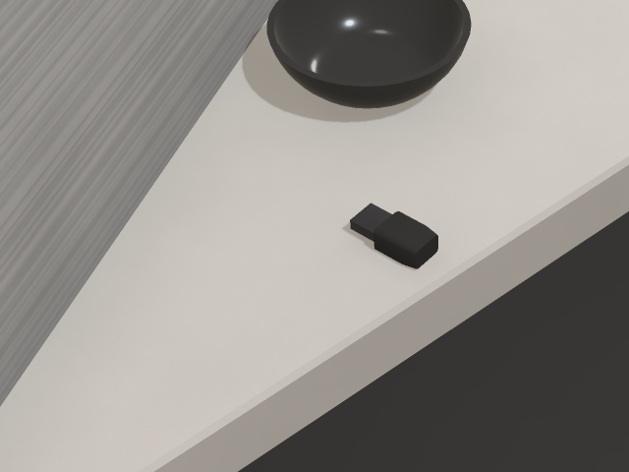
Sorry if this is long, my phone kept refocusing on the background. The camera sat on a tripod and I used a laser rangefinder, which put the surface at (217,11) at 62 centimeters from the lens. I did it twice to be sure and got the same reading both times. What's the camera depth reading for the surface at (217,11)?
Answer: 62 centimeters.
